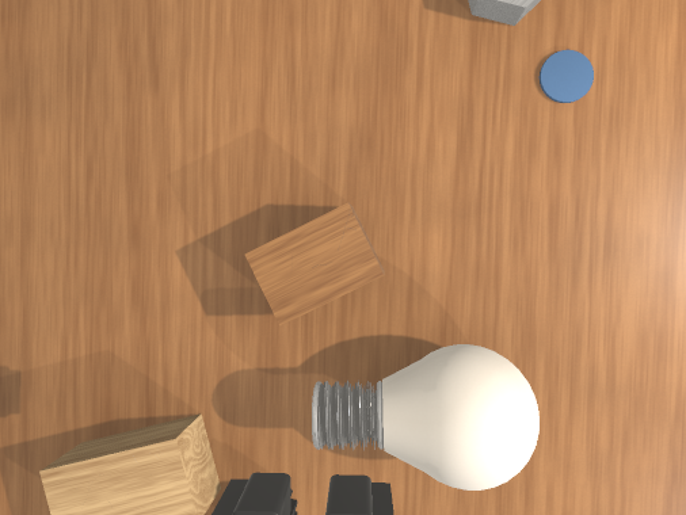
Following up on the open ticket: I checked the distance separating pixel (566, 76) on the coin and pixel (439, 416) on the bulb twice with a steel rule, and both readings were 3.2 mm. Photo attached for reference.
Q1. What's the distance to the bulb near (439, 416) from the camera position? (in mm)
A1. 168 mm.

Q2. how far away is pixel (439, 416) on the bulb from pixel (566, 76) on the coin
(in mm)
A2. About 146 mm, going by the photo. Is 3.2 mm a typo?

